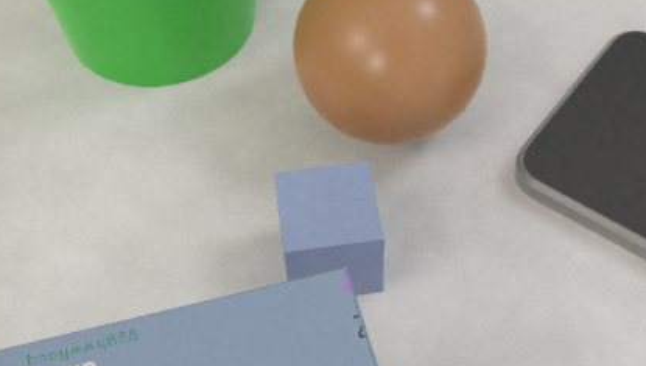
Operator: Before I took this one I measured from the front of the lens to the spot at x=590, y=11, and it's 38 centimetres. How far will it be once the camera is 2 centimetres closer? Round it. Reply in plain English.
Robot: Going by the figure you gave, it's 36 centimetres.
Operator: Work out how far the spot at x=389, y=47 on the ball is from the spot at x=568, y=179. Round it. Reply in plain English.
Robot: The vector from the spot at x=389, y=47 on the ball to the spot at x=568, y=179 has a length of 7 centimetres.
